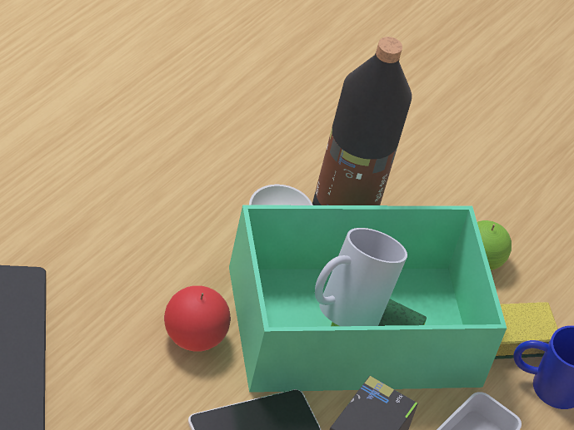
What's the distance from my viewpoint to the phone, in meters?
2.19 metres

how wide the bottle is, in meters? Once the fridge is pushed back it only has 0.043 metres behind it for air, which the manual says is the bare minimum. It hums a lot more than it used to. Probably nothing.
0.08 metres

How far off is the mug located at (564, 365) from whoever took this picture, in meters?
2.25 metres

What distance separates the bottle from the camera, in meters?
2.28 metres

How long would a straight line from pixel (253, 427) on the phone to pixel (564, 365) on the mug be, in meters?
0.39 metres

